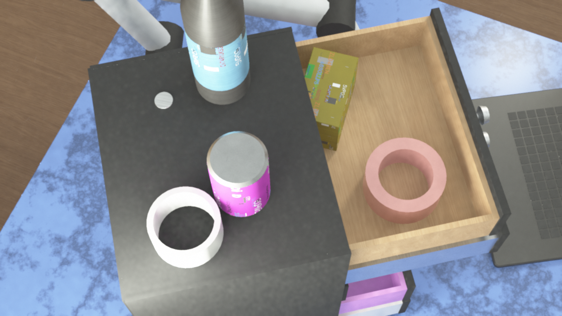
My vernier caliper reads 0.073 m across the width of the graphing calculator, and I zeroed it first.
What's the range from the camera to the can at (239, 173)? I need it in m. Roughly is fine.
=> roughly 1.02 m
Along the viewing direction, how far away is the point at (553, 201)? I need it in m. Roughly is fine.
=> roughly 1.62 m
